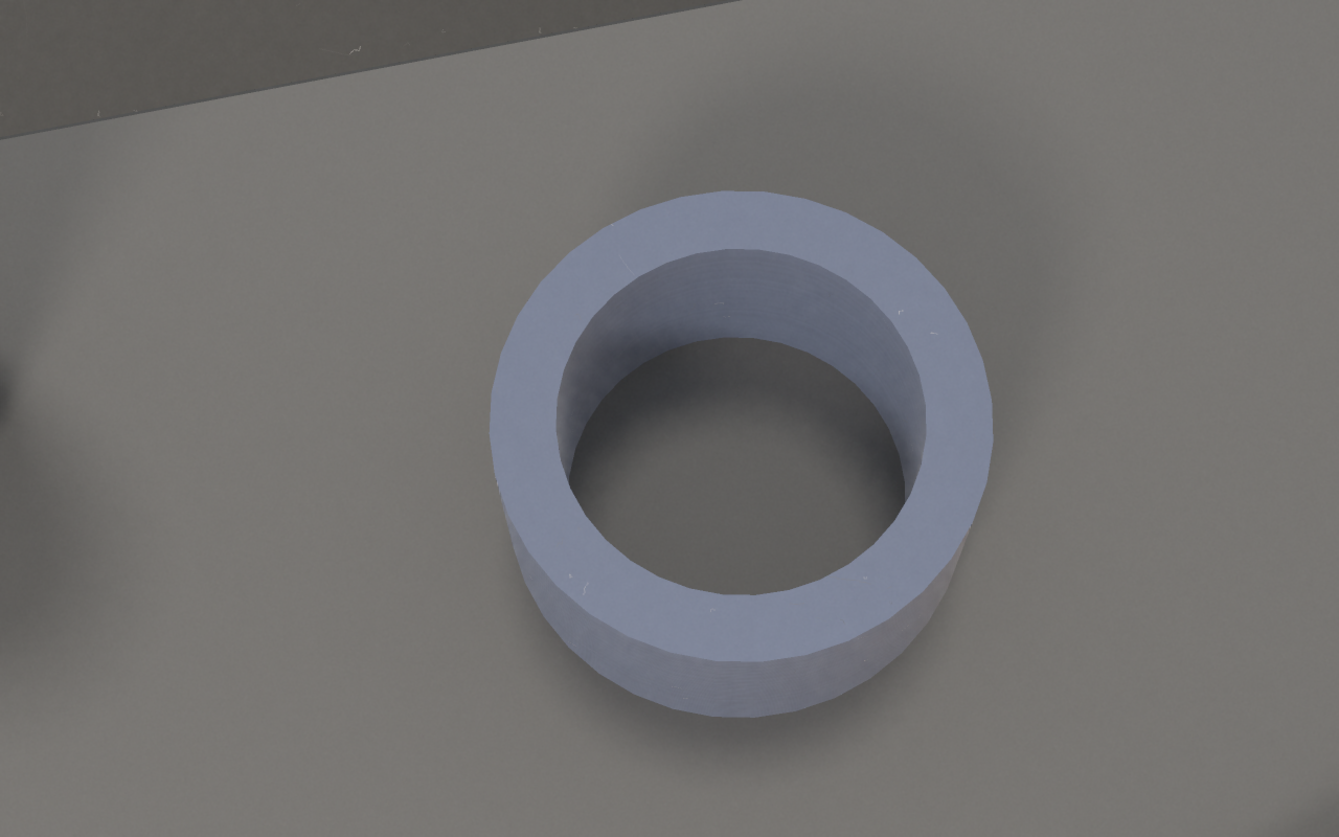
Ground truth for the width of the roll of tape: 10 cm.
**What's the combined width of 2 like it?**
20 cm

